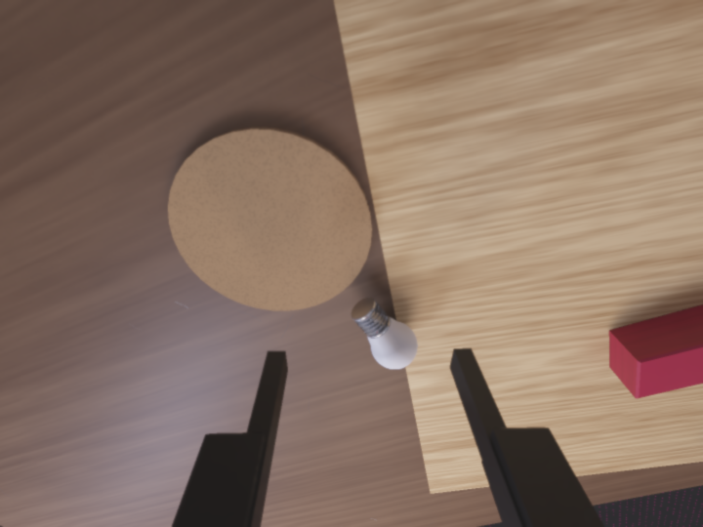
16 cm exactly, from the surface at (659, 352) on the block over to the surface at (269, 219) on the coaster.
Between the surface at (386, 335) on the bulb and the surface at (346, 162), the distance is 6.6 cm.
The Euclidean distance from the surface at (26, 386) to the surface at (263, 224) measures 15.7 cm.
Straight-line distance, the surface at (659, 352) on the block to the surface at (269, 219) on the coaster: 16 cm.
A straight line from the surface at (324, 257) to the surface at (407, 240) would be 3.1 cm long.
